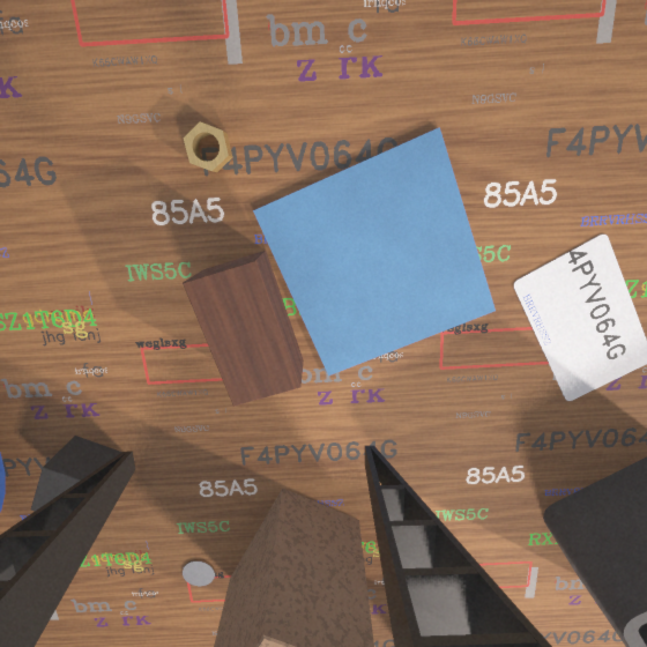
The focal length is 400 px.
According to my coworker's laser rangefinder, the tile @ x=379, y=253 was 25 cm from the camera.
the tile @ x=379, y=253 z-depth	25 cm
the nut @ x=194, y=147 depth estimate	23 cm
